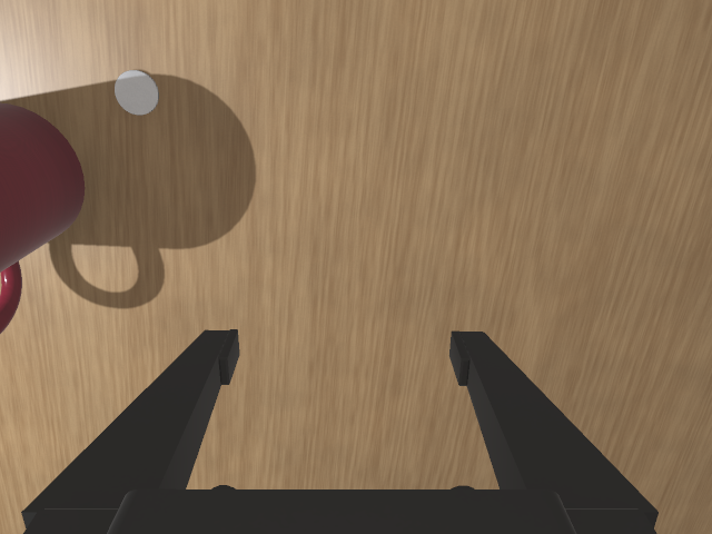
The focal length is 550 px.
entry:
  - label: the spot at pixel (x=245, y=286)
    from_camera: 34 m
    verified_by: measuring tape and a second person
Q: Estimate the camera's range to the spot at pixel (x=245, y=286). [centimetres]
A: It looks closer to 33.5 centimeters, so I'd double-check that 34 m.
